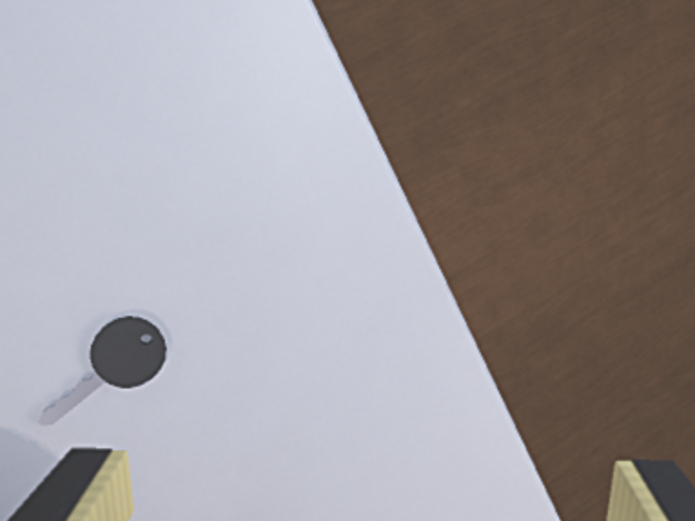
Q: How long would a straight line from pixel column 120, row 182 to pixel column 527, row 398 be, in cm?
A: 114.7
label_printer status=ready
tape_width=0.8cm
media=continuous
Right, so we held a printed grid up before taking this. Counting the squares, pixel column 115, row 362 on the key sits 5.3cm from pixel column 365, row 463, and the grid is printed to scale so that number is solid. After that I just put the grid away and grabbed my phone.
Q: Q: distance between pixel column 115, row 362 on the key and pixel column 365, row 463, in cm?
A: 5.3
